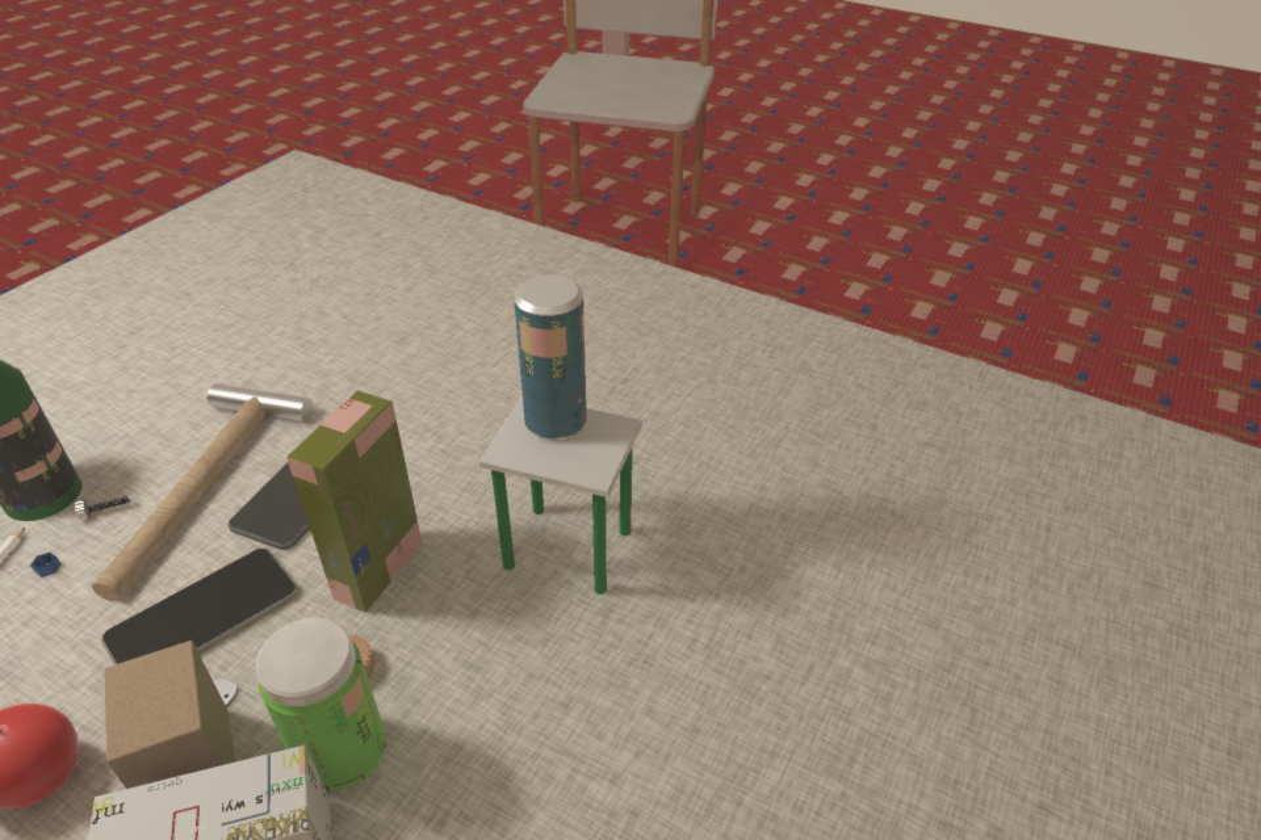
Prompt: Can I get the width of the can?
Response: 5 centimeters

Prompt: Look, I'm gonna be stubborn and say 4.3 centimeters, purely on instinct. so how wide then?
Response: 5 centimeters

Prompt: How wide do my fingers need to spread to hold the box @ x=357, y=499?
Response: 9.4 centimeters

